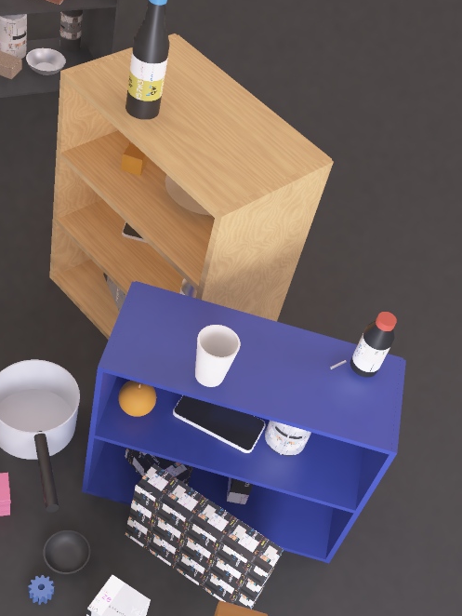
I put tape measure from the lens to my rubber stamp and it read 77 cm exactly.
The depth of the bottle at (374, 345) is 141 cm.
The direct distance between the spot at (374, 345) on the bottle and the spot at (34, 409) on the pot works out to 73 cm.
